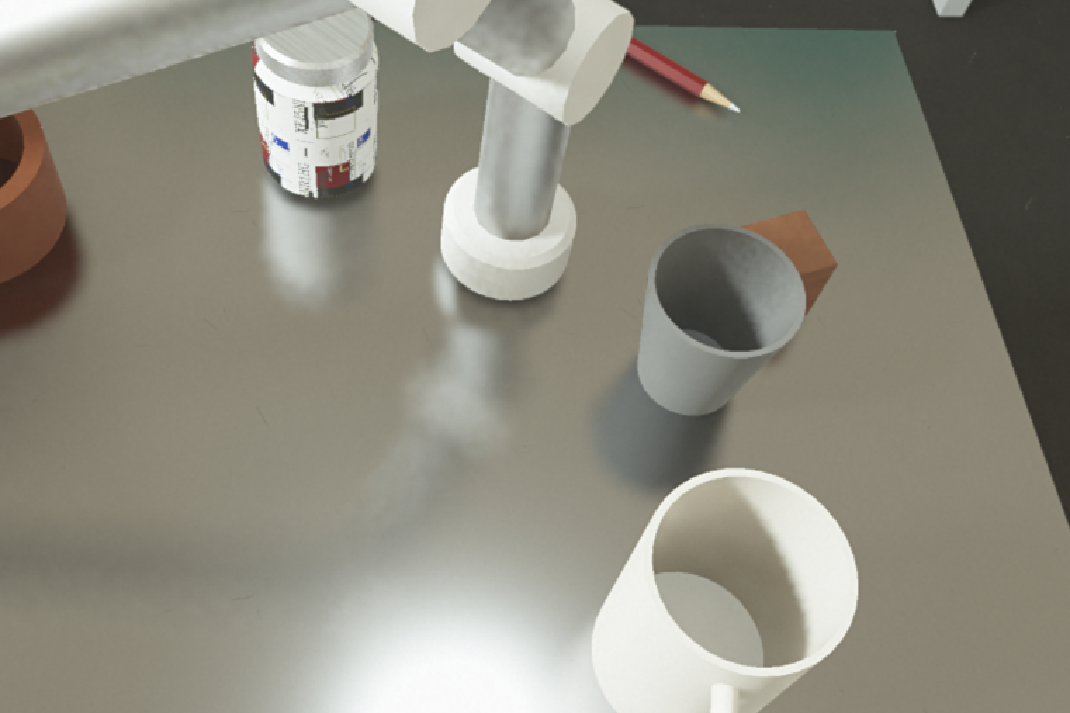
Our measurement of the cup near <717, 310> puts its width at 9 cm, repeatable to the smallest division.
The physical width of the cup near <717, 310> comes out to 9 cm.
